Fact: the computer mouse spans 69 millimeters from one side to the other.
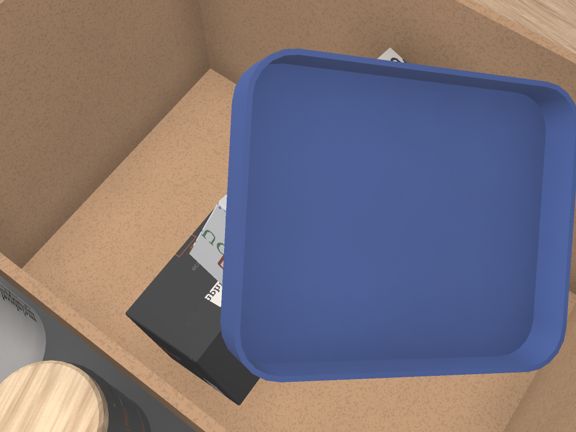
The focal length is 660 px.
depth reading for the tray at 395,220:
318 millimeters
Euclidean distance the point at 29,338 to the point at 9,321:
37 millimeters
